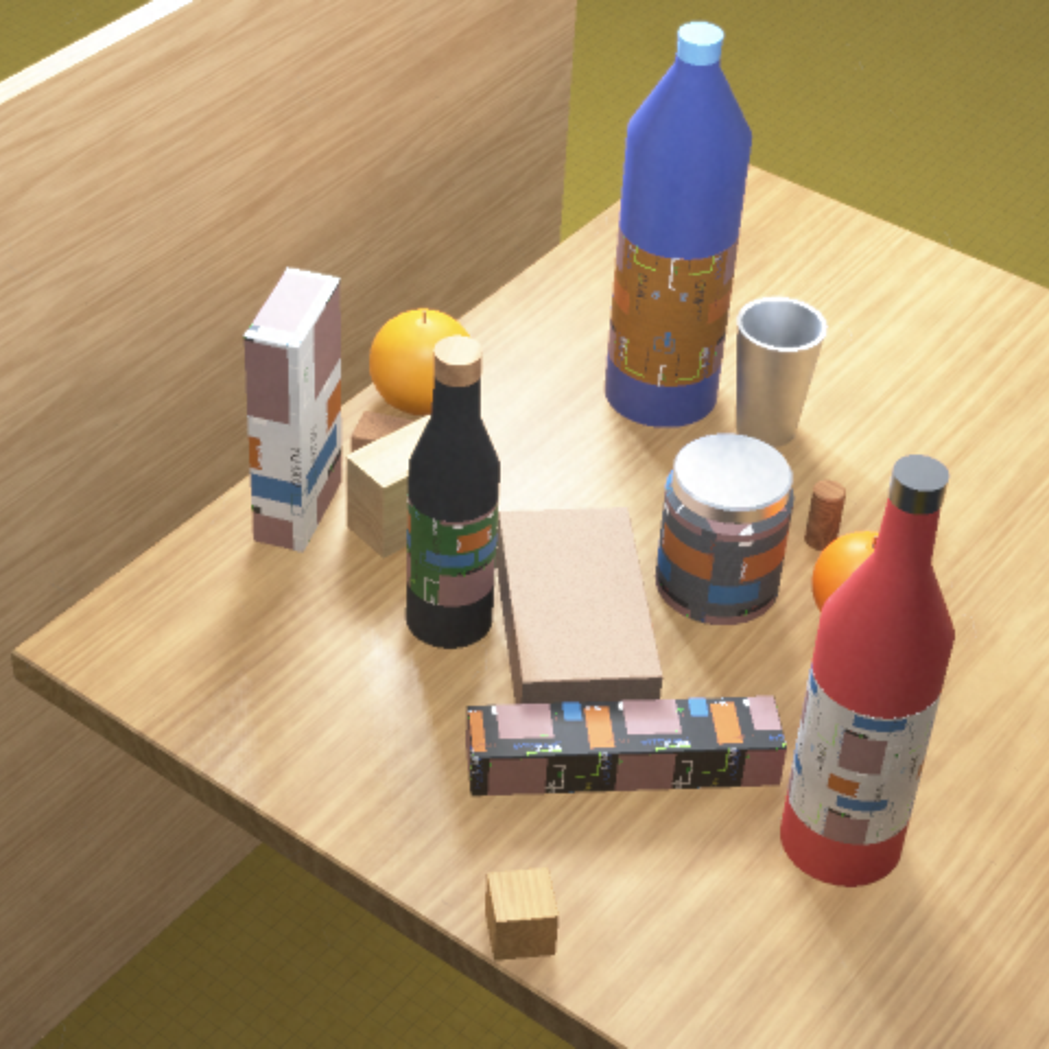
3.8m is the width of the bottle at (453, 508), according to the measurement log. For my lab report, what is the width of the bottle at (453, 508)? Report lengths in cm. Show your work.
3.8m can't be right, so I'll go by the picture.
Depth: about 142.1 cm
Edge pixels: (409, 492), (499, 492)
Size in the image = 499 - 409 = 90 px
Focal length: about 2210 px
Physical size = depth * size in the image / focal length = 142.1 * 90 / 2210 = 5.8 cm
